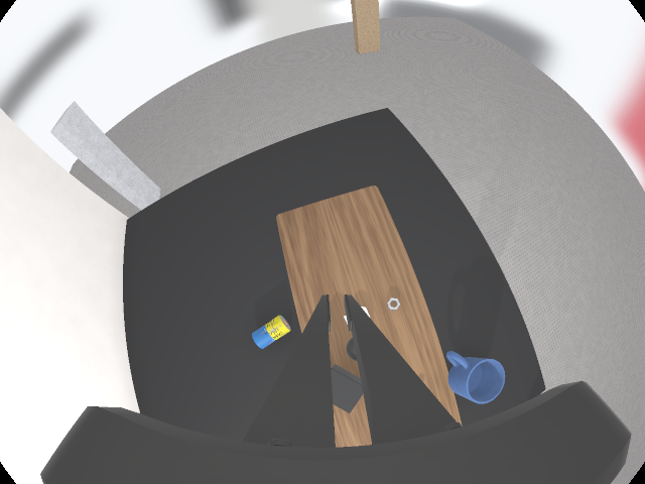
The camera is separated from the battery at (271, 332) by 37.6 cm.
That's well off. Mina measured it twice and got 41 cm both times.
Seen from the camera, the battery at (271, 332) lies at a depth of 41 cm.
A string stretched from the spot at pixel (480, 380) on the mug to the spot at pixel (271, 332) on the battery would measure 40.8 cm.
